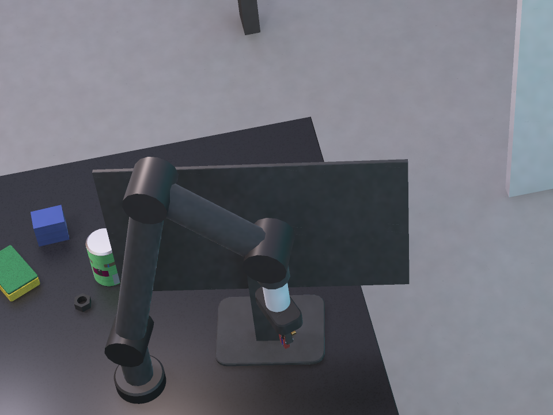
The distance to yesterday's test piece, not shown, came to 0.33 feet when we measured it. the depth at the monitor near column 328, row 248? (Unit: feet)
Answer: 8.9 feet
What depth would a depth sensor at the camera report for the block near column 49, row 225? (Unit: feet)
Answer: 10.1 feet
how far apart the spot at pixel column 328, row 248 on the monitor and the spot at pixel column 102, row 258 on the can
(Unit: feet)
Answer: 1.7 feet
